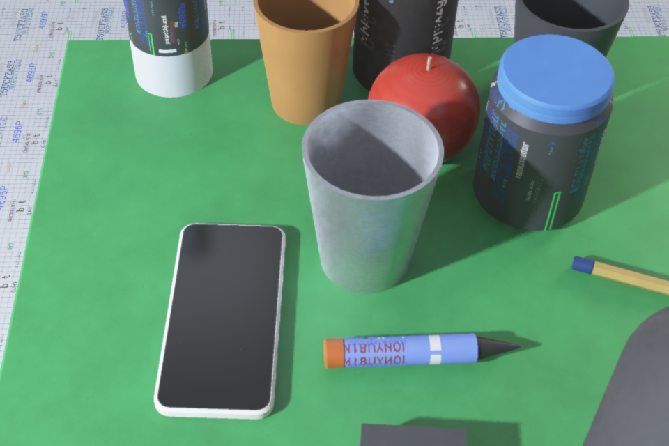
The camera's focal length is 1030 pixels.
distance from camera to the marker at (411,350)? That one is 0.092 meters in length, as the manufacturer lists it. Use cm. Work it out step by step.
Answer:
Real size = 9.2 cm (from the question)
Endpoints: (324, 353), (519, 346)
Apparent size = √((519 - 324)² + (353 - 346)²) = 195 px
Depth = focal length × real size / apparent size = 1030 × 9.2 / 195 = 48.6 cm
